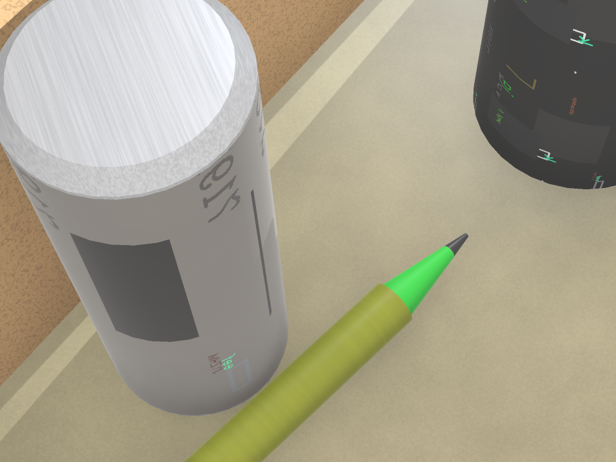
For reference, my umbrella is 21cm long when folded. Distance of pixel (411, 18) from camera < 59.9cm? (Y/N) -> Y.
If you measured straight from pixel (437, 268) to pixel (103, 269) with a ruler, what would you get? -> 12.5cm.
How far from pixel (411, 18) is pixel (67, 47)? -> 19.2cm.
